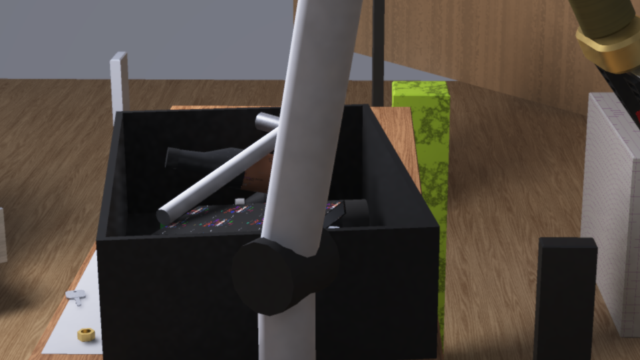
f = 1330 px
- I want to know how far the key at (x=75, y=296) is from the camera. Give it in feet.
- About 5.9 ft.
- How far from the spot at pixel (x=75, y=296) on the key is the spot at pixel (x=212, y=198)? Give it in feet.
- About 1.3 ft.
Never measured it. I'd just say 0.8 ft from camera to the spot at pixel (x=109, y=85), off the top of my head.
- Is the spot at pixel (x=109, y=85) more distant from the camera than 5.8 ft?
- Yes.
